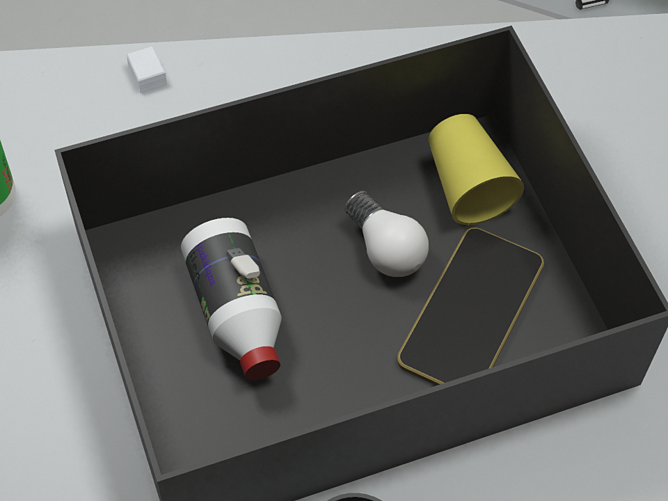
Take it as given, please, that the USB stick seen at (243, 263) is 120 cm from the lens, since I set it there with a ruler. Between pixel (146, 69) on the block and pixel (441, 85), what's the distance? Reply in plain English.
Straight line: 31.1 cm.
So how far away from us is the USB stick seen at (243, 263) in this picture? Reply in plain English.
The depth is 120 cm.
